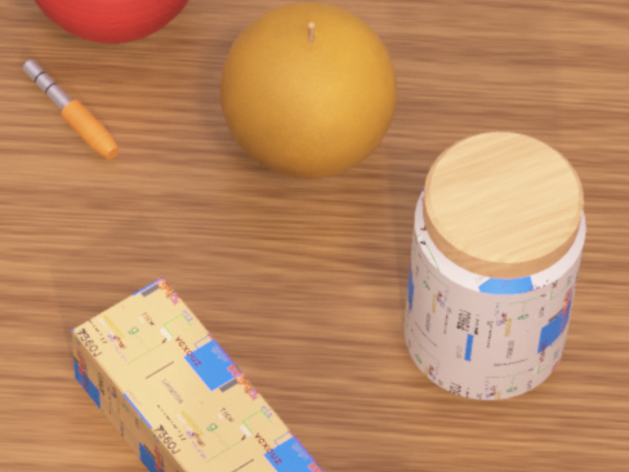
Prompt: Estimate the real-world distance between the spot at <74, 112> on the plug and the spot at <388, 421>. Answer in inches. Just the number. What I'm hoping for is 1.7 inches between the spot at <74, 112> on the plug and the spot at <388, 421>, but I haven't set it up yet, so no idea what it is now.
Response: 7.6

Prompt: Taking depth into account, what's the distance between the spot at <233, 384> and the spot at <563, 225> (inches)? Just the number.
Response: 5.6

